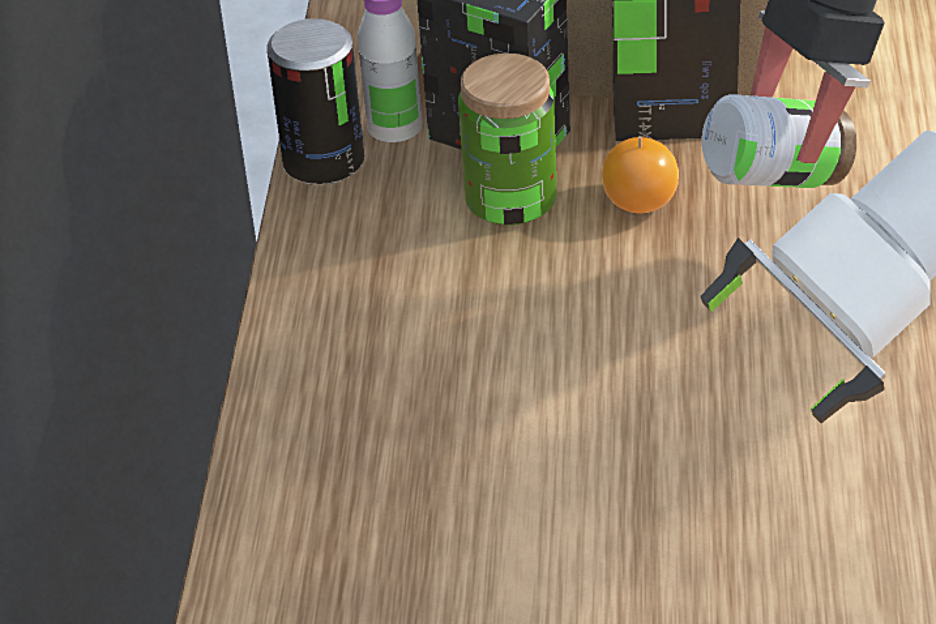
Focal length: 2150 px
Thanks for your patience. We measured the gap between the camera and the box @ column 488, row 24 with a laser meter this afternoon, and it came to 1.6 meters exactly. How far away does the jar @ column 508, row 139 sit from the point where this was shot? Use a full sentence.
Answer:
Along the camera's viewing axis, the jar @ column 508, row 139 is 1.56 meters out.
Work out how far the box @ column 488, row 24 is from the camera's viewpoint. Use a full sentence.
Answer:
Relative to the camera, the box @ column 488, row 24 sits at a depth of 1.6 meters.
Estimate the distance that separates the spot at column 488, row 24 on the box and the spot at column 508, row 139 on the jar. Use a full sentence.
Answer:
The direct distance between the spot at column 488, row 24 on the box and the spot at column 508, row 139 on the jar works out to 0.09 meters.
